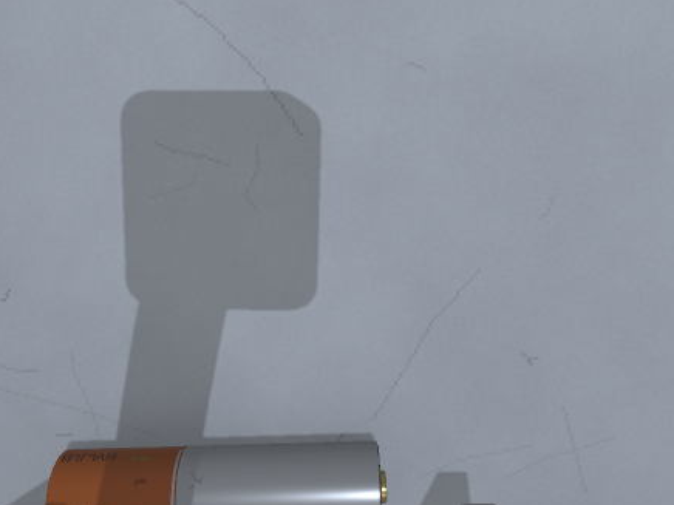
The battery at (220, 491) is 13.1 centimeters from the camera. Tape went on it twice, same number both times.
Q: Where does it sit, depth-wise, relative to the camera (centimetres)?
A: 13.1
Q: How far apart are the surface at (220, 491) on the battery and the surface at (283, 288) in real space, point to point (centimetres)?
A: 4.1
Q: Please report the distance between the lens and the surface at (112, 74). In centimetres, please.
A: 13
